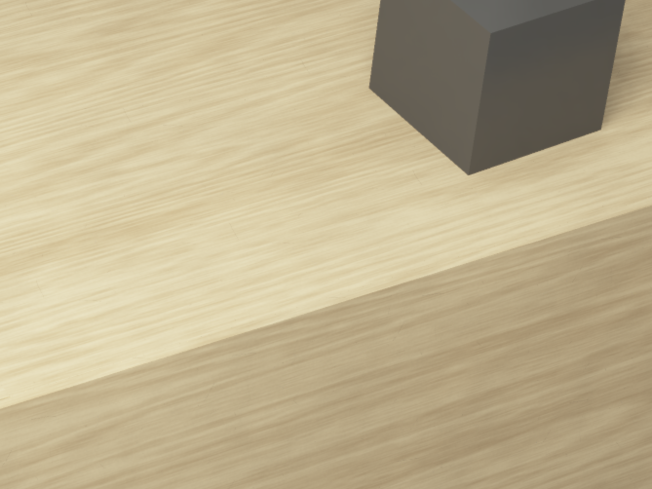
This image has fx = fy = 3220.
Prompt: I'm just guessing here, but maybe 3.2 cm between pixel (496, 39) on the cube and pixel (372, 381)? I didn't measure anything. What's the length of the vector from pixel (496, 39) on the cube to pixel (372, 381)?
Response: 12.2 cm

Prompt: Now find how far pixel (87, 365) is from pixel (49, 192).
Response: 9.2 cm

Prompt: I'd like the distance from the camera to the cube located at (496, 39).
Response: 108.6 cm

